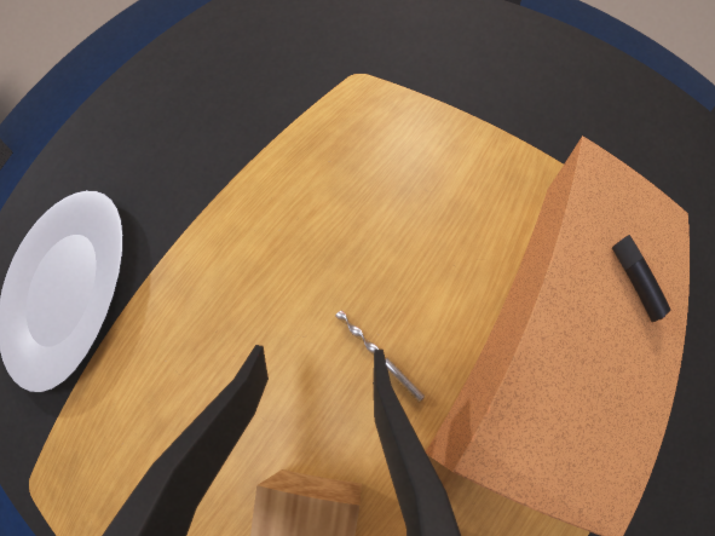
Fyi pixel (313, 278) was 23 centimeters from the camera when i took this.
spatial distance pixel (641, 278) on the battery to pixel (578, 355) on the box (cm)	6.1
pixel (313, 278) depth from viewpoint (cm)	23
